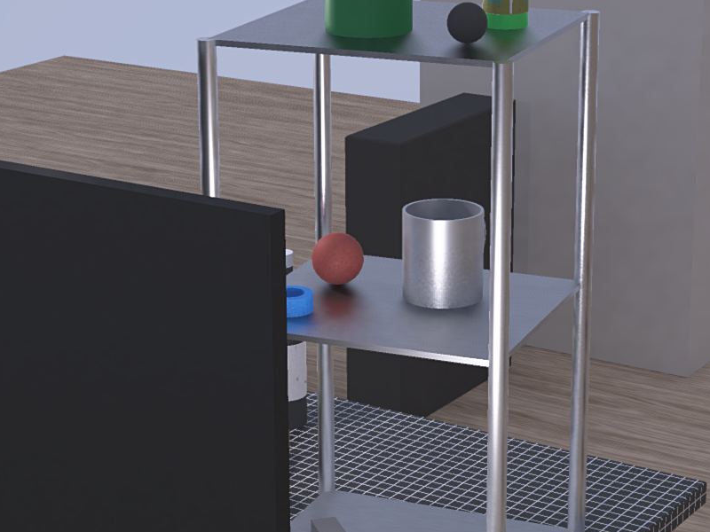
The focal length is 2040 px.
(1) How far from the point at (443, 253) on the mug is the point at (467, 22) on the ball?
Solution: 0.28 meters.
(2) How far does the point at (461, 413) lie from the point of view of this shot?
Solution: 4.6 meters.
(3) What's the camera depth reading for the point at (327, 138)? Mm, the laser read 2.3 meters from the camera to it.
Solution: 2.3 meters.
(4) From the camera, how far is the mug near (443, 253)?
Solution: 2.13 meters.
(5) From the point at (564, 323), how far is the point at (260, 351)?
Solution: 3.4 meters.
